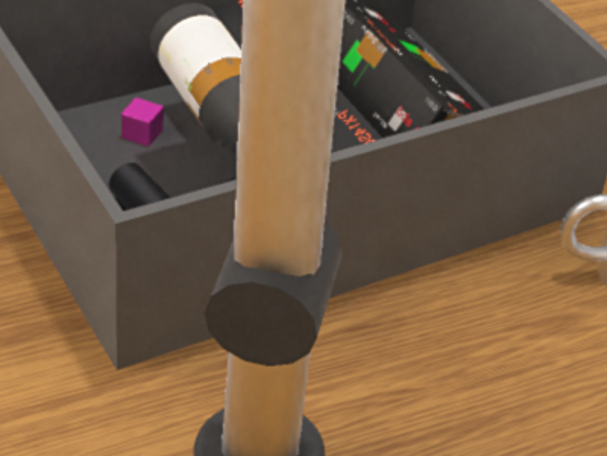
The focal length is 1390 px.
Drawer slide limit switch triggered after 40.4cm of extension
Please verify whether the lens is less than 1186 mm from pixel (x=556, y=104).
Yes

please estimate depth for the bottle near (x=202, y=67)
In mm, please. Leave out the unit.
908

